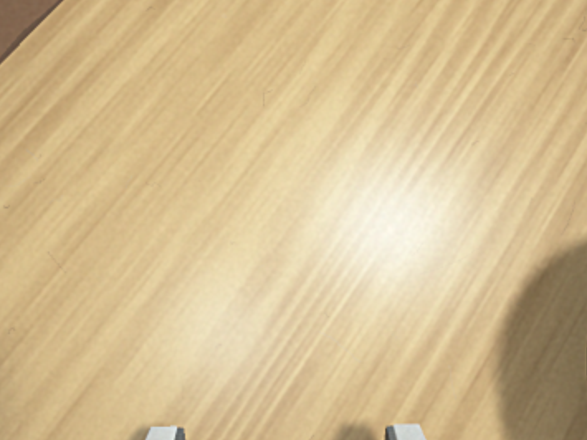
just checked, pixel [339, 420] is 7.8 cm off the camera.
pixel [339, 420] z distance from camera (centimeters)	7.8
